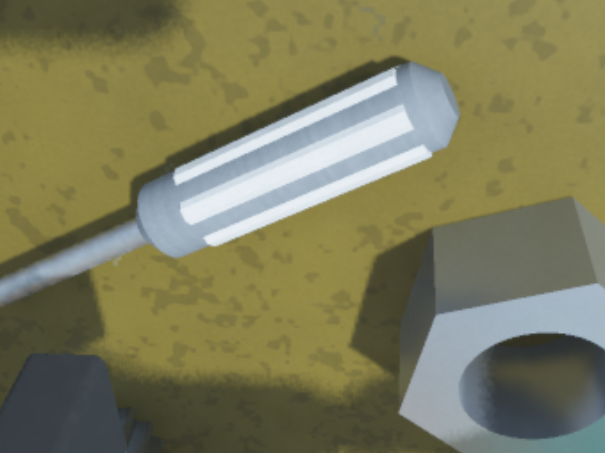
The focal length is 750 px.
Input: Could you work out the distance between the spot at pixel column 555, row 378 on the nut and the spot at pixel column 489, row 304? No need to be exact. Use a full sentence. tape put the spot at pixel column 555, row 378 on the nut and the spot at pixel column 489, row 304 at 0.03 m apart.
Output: Measured point to point, the spot at pixel column 555, row 378 on the nut and the spot at pixel column 489, row 304 are 0.03 m apart.
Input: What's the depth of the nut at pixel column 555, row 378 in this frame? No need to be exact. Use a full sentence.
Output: The camera sees the nut at pixel column 555, row 378 at a depth of 0.11 m.
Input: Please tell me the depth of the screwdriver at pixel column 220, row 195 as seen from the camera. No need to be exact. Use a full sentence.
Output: Relative to the camera, the screwdriver at pixel column 220, row 195 sits at a depth of 0.09 m.
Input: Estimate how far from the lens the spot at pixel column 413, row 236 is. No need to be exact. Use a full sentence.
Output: The range from the camera to the spot at pixel column 413, row 236 is 0.11 m.
